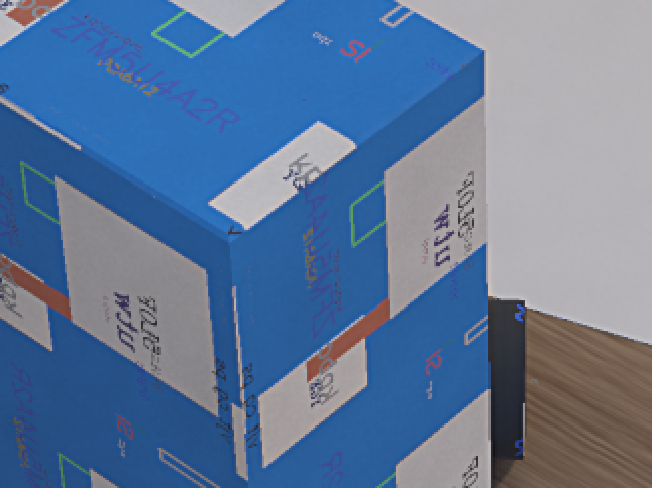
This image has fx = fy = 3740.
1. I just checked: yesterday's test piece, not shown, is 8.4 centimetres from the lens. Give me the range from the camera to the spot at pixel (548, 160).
about 84.5 centimetres
